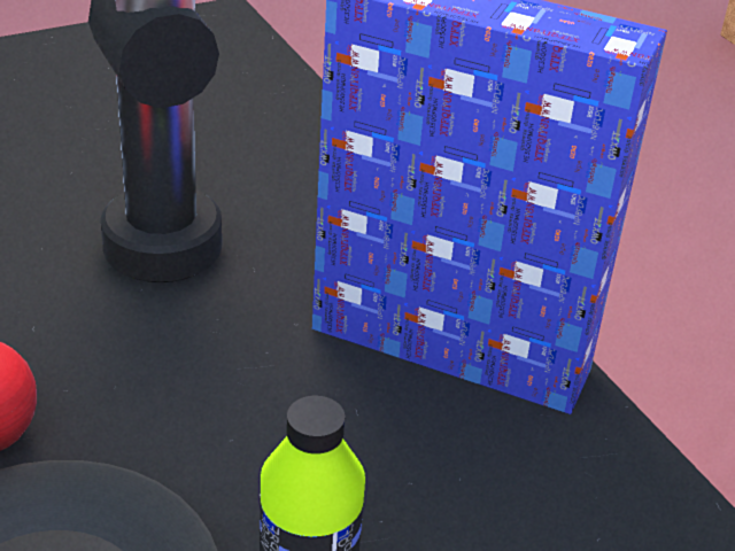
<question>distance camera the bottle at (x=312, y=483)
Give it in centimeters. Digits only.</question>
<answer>65.9</answer>
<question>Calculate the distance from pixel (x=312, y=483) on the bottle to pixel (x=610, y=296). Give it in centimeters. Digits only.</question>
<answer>188.3</answer>
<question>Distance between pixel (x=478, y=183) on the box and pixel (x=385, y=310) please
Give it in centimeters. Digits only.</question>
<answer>13.9</answer>
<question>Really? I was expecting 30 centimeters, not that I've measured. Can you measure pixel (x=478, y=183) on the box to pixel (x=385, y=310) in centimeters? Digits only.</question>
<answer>13.9</answer>
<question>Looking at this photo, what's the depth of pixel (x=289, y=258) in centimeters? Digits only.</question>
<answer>101.2</answer>
